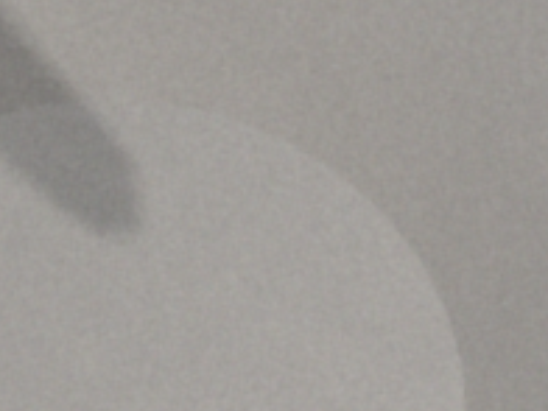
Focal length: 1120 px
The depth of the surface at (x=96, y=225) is 15.1cm.
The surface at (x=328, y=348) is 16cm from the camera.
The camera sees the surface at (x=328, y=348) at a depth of 16cm.
